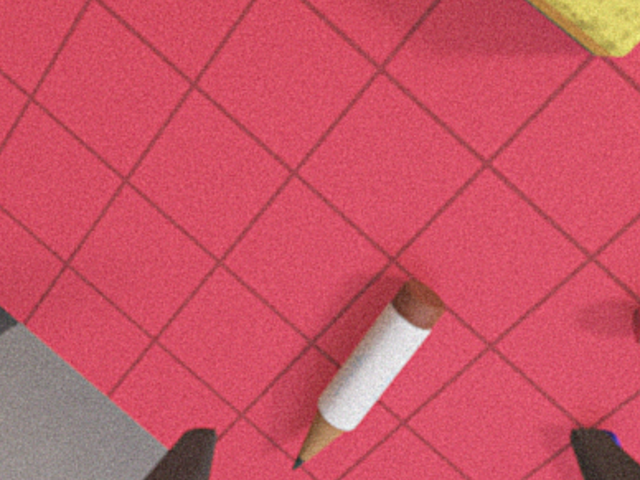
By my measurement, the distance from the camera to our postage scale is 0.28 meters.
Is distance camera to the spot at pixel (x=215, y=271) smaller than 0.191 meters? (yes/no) no
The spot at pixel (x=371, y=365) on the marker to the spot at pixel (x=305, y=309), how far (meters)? That's roughly 0.036 meters.
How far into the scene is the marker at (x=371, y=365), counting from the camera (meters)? Around 0.216 meters.
